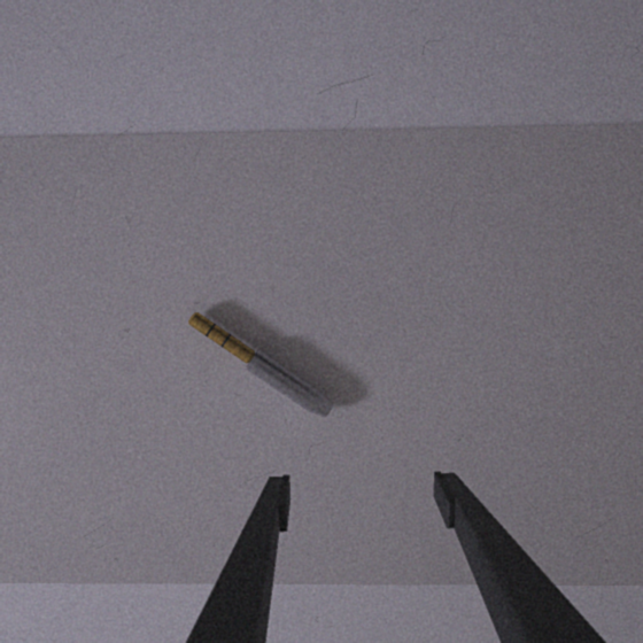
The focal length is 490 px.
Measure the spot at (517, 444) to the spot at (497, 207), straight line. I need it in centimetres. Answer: Approximately 10.2 centimeters.
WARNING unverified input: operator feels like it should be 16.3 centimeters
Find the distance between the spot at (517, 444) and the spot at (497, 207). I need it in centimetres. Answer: Approximately 10.2 centimeters.
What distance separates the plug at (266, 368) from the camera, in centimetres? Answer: Approximately 20 centimeters.
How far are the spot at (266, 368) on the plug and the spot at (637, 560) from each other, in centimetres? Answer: Approximately 19 centimeters.
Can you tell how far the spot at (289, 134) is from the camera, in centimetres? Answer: Approximately 19.1 centimeters.
